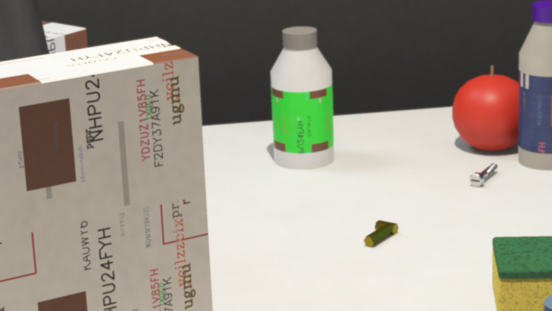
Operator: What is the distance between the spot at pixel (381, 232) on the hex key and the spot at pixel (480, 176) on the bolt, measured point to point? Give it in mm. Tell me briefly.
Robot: roughly 145 mm
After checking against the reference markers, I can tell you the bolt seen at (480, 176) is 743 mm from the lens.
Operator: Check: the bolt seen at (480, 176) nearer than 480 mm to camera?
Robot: No.
